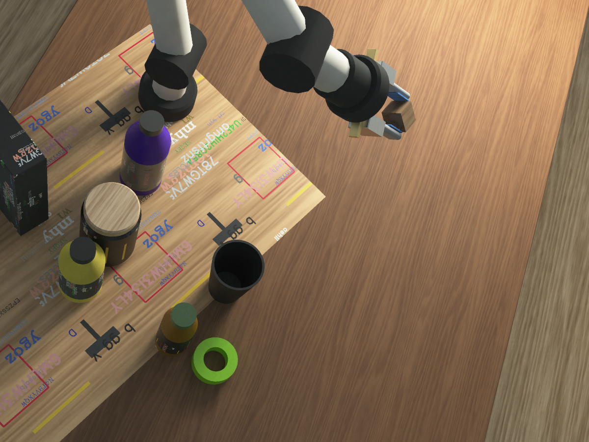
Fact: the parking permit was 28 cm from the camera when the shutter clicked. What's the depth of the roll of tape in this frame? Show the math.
True span ≈ 5.6 cm
Endpoints: (197, 347), (231, 374)
Span in the image = √((231 - 197)² + (374 - 347)²) = 43 px
Focal length ≈ 840 px
Distance from the camera = focal length × true span / span in the image = 840 × 5.6 / 43 = 109.4 cm
